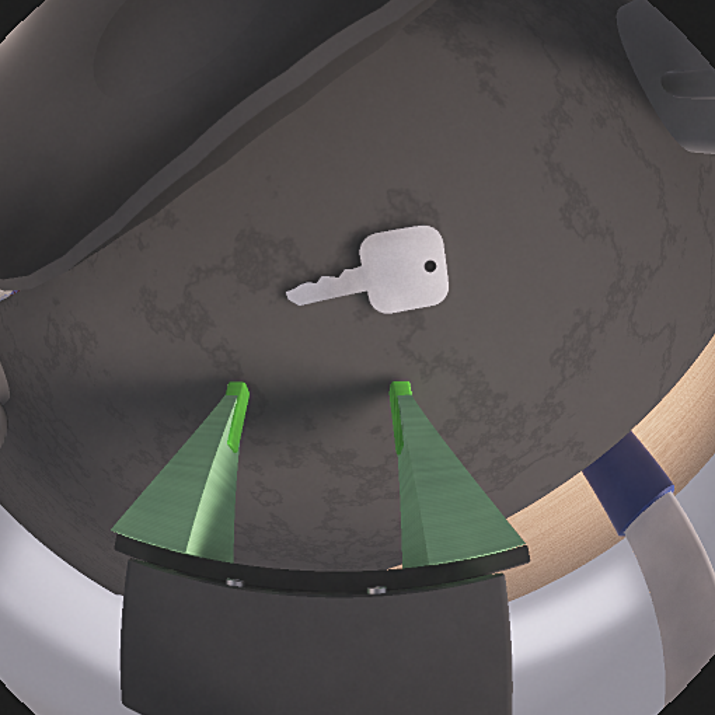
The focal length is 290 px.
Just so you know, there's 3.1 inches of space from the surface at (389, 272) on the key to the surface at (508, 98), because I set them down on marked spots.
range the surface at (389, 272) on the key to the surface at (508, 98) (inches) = 3.1
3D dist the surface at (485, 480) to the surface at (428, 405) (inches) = 2.8
